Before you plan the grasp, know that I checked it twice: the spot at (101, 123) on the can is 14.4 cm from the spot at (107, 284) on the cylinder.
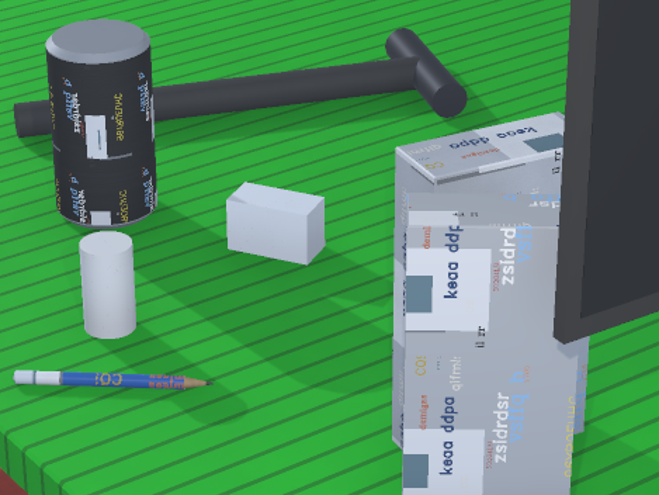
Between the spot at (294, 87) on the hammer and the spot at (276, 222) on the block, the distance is 22.8 cm.
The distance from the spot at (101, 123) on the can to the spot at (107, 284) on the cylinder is 14.4 cm.
